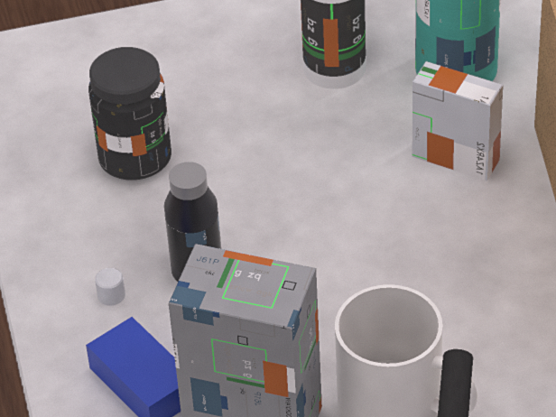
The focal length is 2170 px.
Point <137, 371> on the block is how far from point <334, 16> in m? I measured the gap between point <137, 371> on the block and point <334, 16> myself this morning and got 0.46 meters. 0.46 meters
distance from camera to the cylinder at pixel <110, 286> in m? around 2.11 meters
